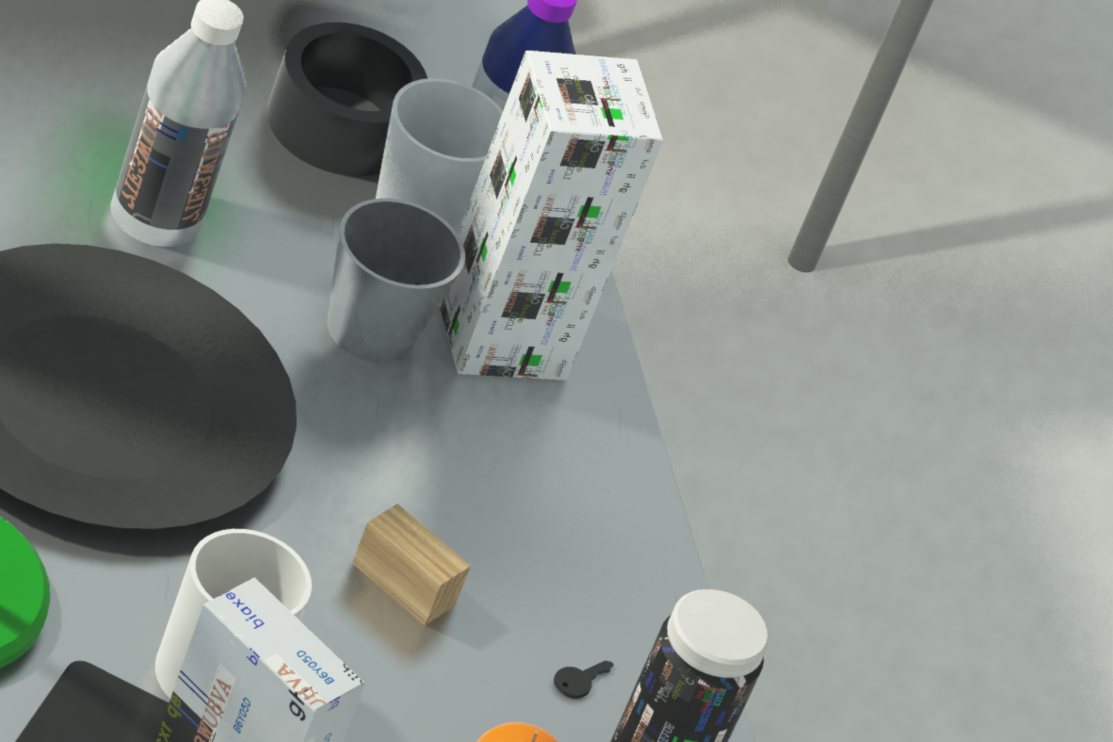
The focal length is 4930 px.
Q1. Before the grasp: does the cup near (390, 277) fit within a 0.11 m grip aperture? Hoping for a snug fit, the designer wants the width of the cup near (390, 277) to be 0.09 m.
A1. Yes

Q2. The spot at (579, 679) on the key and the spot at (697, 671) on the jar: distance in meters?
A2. 0.17

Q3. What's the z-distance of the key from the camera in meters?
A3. 2.95

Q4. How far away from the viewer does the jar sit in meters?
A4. 2.79

